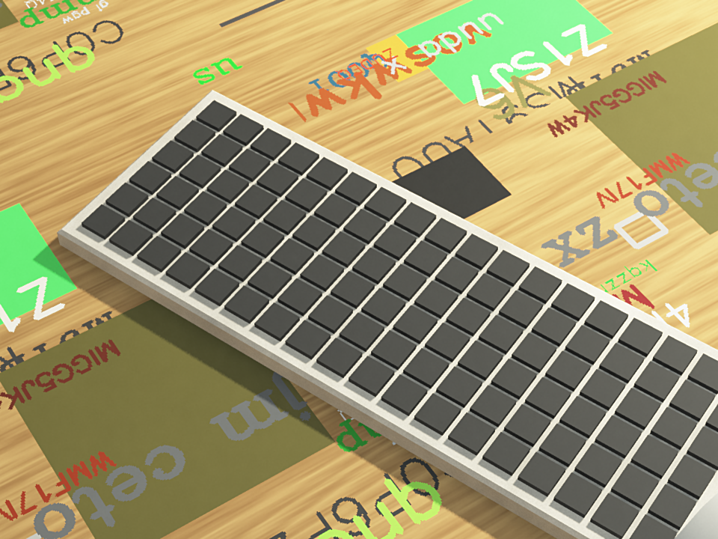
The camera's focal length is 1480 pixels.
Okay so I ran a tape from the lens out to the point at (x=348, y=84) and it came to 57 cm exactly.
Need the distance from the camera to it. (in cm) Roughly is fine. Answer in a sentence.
The depth is 57 cm.
